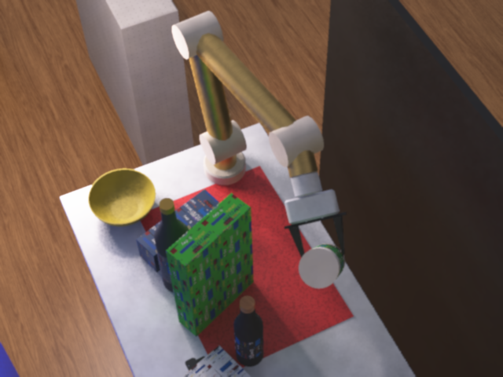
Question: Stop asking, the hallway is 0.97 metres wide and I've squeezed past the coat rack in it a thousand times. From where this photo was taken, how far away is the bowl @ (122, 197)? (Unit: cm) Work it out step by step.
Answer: True span: about 16.0 cm
Edges: (87, 197), (155, 197)
Span in the image = 155 - 87 = 68 px
Focal length: about 910 px
Distance = focal length * true span / span in the image = 910 * 16.0 / 68 = 214.1 cm
